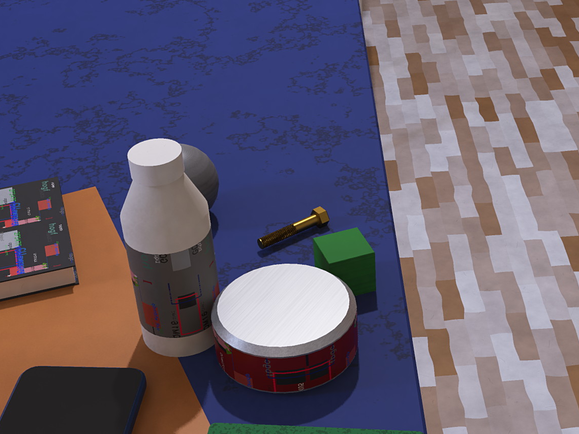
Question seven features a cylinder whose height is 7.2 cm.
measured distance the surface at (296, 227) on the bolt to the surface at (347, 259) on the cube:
8 cm
